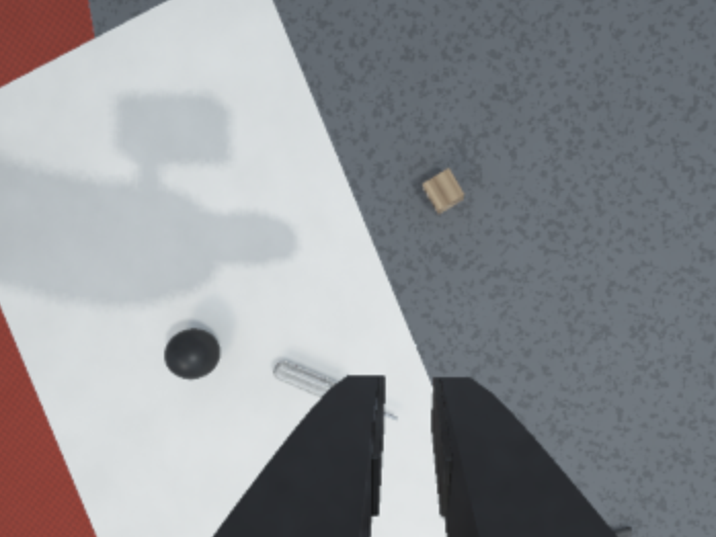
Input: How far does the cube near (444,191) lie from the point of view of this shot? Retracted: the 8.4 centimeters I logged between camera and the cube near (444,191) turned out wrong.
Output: 31.5 centimeters
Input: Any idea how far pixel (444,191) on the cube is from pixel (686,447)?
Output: 26.4 centimeters
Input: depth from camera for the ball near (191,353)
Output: 33.4 centimeters
